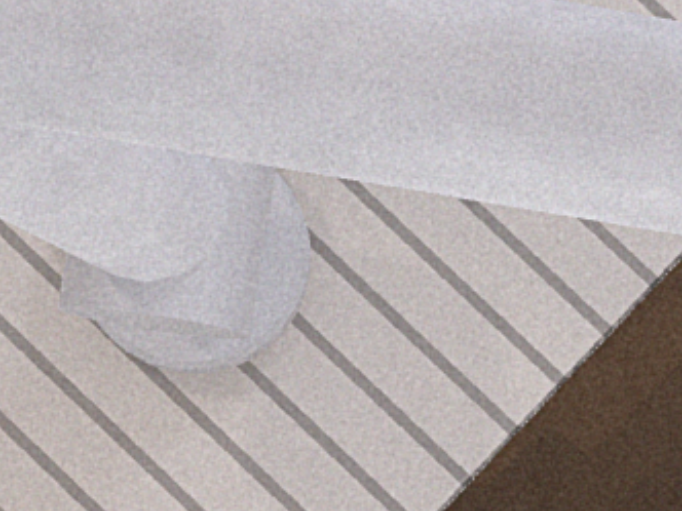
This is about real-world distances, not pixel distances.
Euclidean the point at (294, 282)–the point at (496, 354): 12 centimetres.
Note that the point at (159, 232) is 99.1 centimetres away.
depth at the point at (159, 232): 99.1 centimetres.
